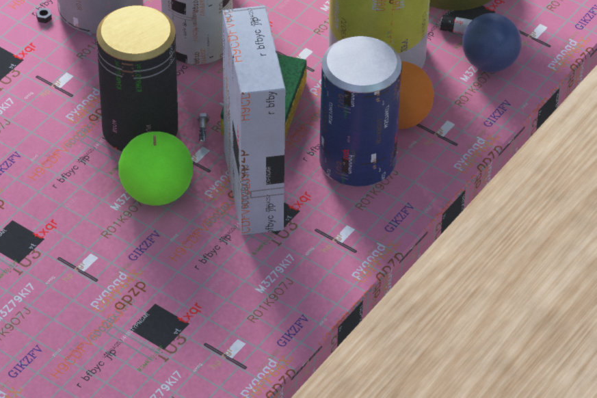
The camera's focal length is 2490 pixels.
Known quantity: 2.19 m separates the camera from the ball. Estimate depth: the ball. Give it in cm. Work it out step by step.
Distance from the camera = 219.0 cm (your figure)
So the depth is 219.0 cm.
